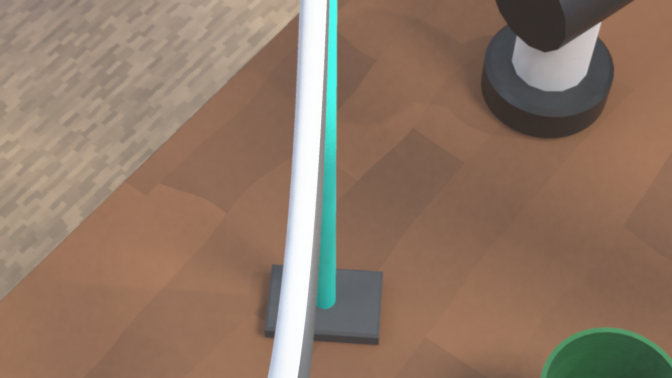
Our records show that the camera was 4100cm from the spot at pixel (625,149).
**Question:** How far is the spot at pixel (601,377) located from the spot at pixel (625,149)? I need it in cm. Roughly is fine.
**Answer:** About 23cm.

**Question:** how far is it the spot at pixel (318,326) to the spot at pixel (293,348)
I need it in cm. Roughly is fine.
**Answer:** About 33cm.

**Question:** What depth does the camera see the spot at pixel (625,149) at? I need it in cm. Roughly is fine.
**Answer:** It looks closer to 89cm, so I'd double-check that 4100cm.

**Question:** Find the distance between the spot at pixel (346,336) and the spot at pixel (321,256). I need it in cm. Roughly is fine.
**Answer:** About 8cm.

